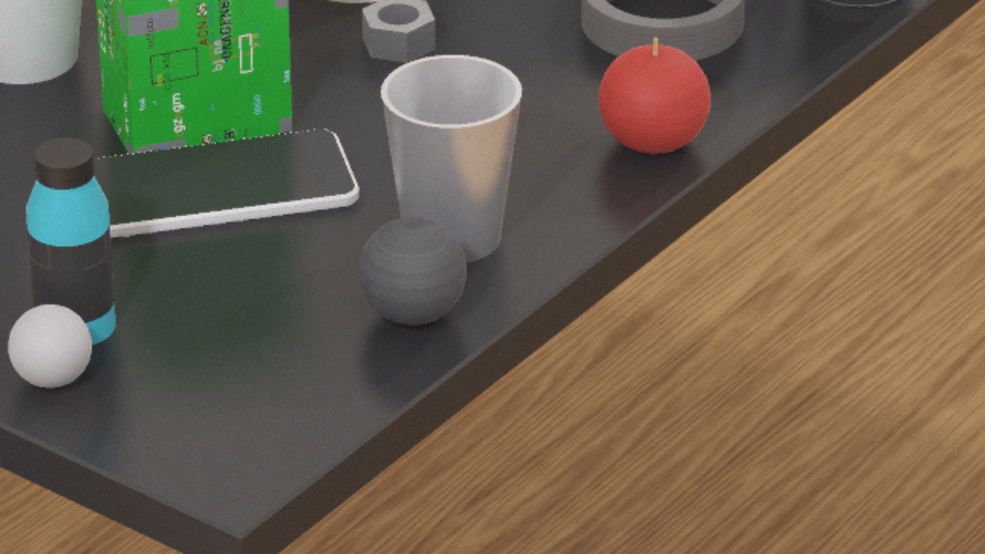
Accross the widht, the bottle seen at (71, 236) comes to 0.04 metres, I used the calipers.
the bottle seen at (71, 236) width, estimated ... 0.04 metres
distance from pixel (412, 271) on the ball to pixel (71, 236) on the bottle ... 0.17 metres
